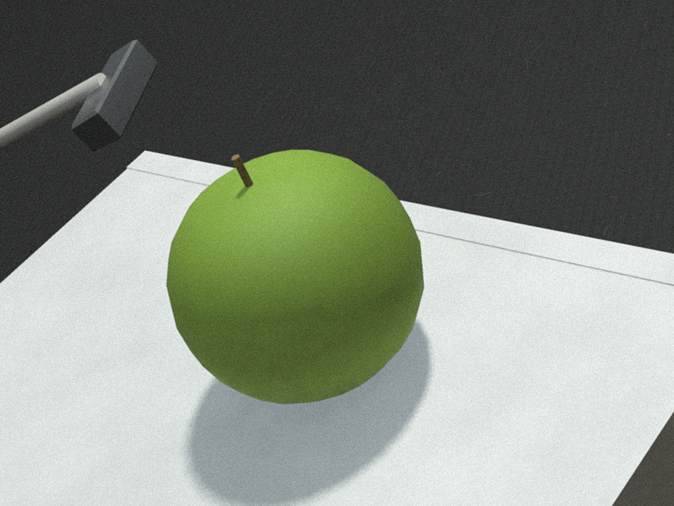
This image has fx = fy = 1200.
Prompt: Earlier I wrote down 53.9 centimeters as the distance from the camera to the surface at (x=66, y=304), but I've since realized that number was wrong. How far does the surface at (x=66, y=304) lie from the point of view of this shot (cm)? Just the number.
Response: 47.5

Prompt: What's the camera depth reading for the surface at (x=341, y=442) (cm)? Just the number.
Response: 36.1

